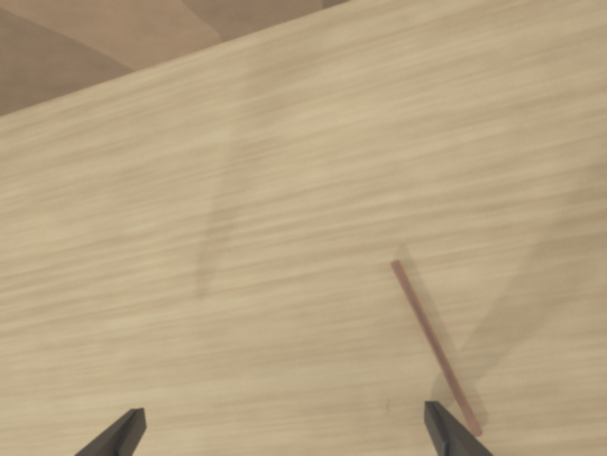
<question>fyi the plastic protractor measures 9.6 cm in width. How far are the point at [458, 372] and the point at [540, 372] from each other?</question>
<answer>approx. 2.6 cm</answer>
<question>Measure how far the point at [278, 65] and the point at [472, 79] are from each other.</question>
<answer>approx. 6.7 cm</answer>
